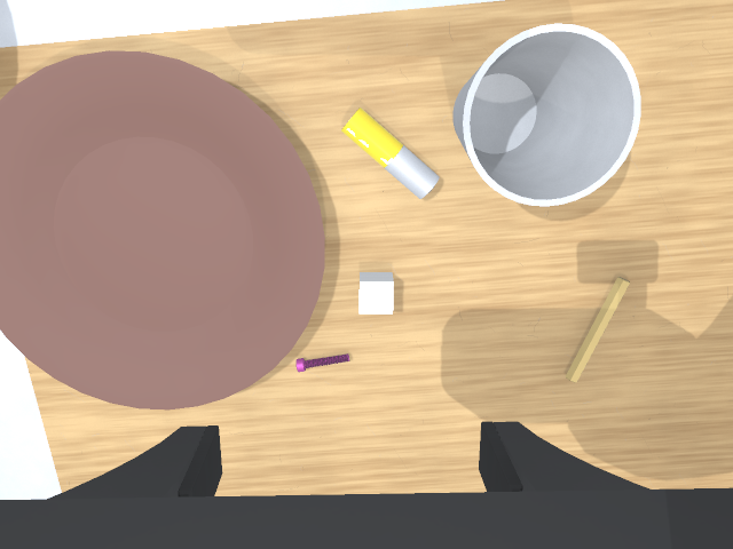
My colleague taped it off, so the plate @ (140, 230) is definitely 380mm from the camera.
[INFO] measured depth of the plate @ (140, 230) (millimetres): 380
